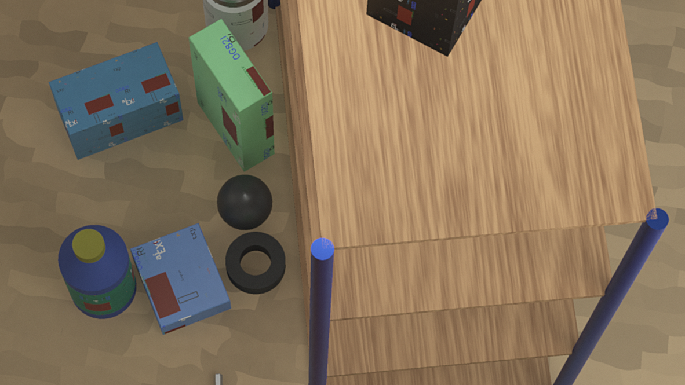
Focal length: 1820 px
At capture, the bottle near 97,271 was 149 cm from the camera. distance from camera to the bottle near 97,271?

149 cm

